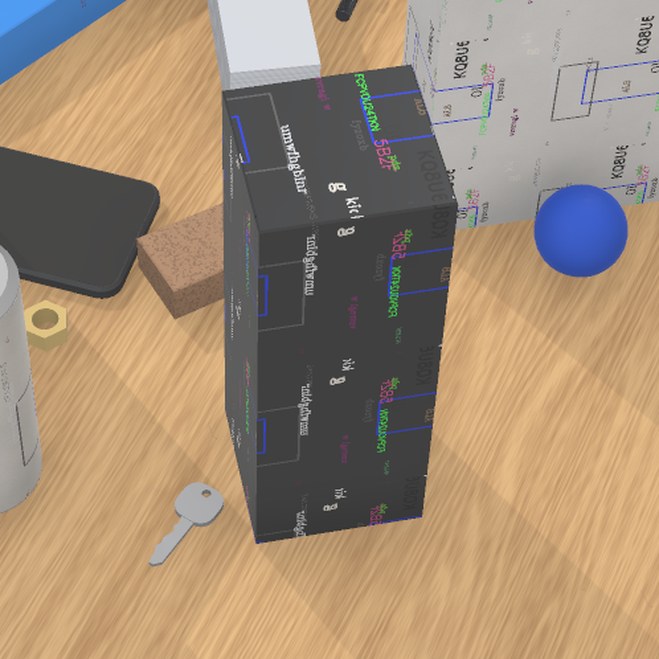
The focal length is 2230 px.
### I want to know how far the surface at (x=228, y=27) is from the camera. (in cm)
The surface at (x=228, y=27) sits about 107 cm away.

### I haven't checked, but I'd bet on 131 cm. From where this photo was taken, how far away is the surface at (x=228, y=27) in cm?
Close to 107 cm.

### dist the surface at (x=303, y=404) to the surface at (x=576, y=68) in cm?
Roughly 22 cm.

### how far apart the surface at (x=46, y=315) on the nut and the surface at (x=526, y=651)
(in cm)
Close to 27 cm.

